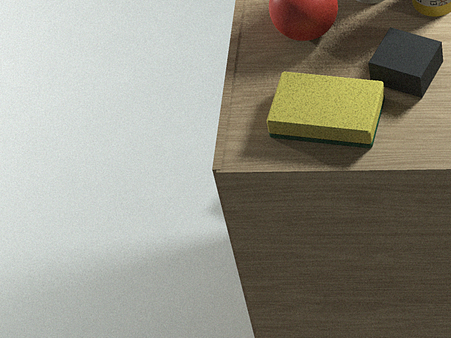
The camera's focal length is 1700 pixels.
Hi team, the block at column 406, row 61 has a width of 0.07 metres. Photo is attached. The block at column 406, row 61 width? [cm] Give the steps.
True size ~ 7.0 cm, as given
There's nothing to calculate: the width is 7.0 cm.
